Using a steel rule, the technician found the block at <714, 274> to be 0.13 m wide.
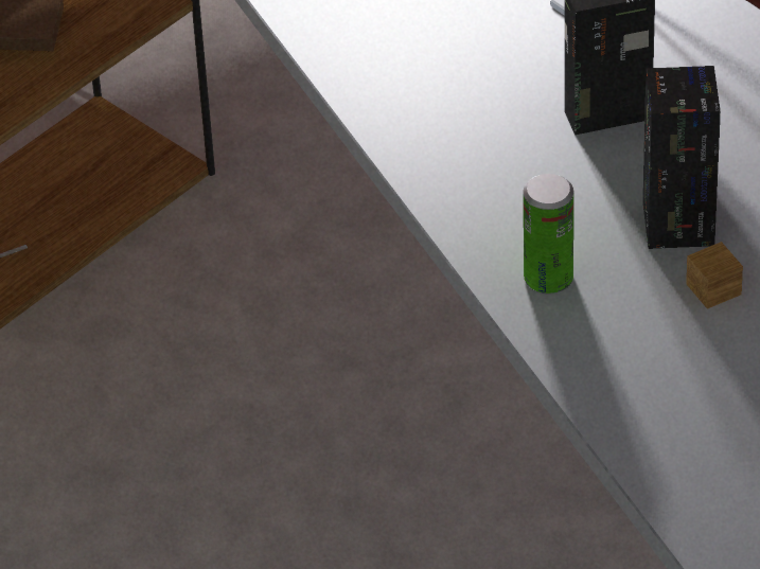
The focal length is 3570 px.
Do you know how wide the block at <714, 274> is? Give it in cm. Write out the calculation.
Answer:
Real size = 13.0 cm (as stated)
Answer: 13.0 cm
